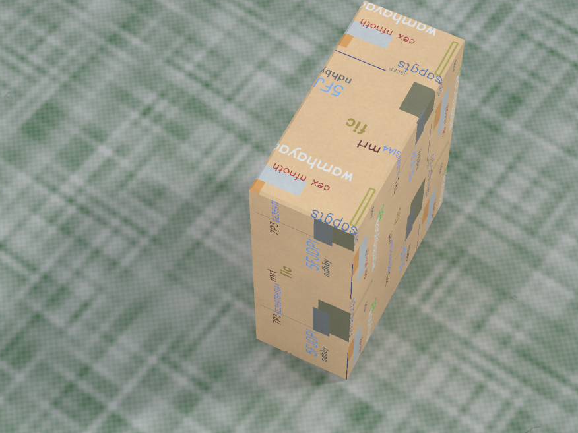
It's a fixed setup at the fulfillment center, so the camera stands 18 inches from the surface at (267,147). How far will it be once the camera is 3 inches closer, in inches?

15 inches

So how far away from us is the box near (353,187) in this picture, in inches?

14.4 inches

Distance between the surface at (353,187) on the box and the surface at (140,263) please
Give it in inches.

3.6 inches

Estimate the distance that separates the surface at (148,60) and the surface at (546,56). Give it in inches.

4.4 inches

